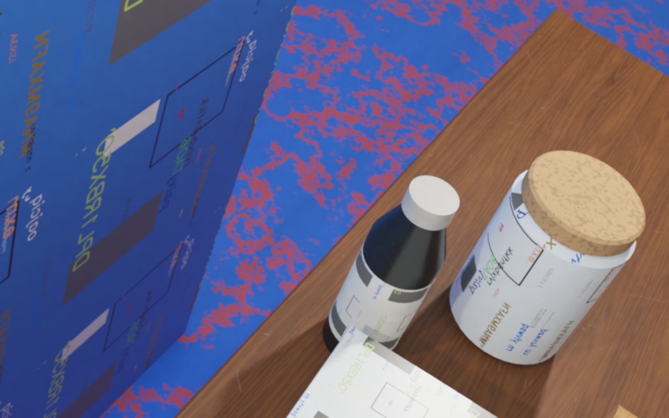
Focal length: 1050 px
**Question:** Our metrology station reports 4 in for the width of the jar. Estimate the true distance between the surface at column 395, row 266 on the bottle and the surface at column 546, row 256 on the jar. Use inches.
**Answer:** 4.8 in

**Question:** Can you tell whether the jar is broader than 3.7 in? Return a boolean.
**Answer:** true

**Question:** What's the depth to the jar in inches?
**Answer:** 30.5 in

